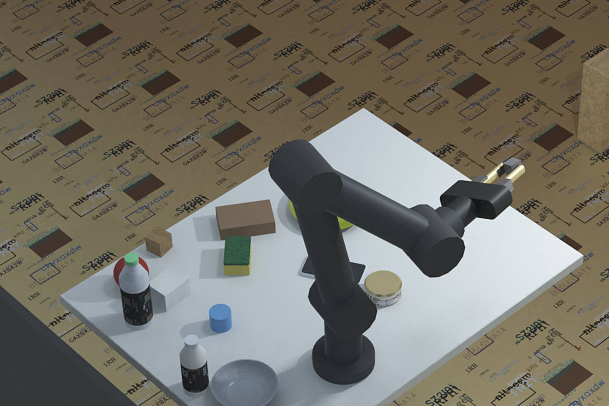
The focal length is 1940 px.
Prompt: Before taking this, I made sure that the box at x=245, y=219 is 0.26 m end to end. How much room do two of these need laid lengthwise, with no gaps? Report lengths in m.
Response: 0.52

